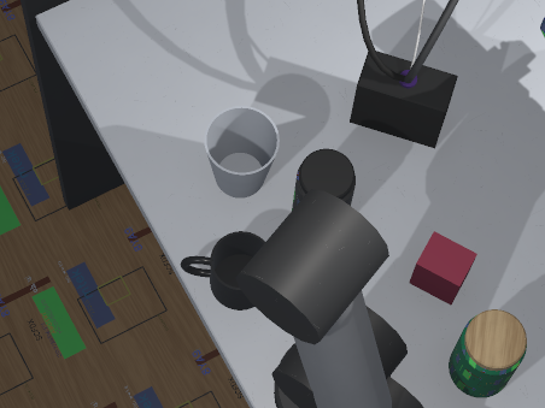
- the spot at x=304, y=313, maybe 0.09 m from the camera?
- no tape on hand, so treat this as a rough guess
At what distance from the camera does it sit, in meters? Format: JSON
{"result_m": 1.67}
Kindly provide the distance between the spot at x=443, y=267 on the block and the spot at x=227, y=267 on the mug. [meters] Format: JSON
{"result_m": 0.27}
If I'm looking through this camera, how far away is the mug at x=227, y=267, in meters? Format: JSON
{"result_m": 2.13}
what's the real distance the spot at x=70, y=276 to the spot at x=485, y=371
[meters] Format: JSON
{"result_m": 1.08}
